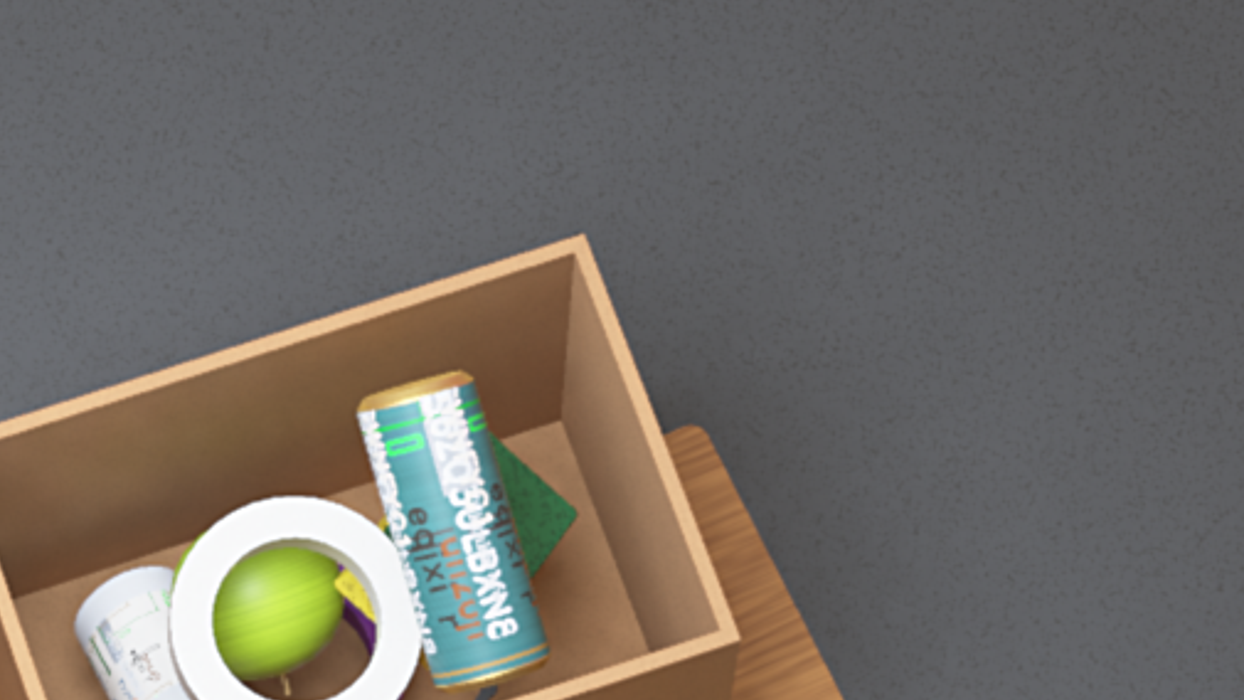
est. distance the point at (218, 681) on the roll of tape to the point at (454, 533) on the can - 0.12 m
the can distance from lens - 3.24 m
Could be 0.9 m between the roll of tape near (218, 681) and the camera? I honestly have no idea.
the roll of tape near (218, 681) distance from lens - 3.27 m
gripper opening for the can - 0.05 m
